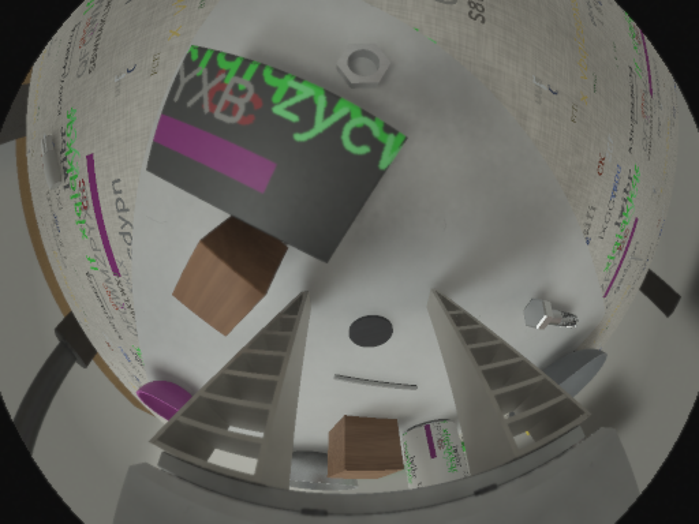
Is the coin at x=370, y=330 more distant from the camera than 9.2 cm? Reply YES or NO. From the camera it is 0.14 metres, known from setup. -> YES
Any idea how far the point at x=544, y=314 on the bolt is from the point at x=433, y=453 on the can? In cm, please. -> It comes to 19.7 cm.
